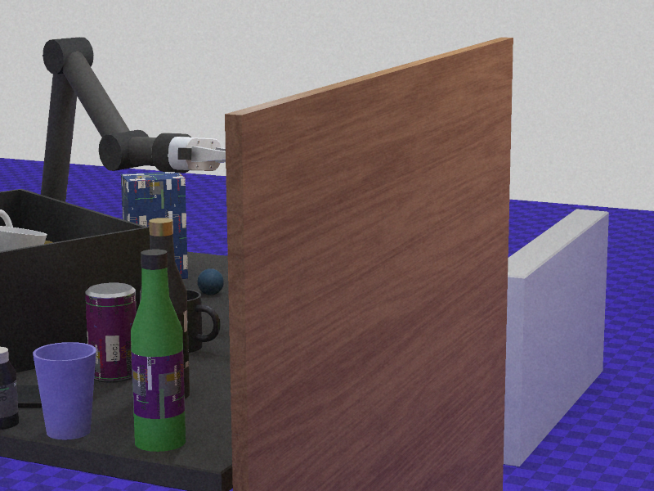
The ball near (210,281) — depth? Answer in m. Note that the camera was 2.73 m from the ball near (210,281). Relative to the camera, the ball near (210,281) sits at a depth of 2.73 m.
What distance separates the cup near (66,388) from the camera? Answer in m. Seen from the camera, the cup near (66,388) lies at a depth of 2 m.
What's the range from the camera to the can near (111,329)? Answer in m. The can near (111,329) sits 2.24 m from the camera.
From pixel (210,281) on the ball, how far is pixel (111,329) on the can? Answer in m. The distance from pixel (210,281) on the ball to pixel (111,329) on the can is 0.51 m.
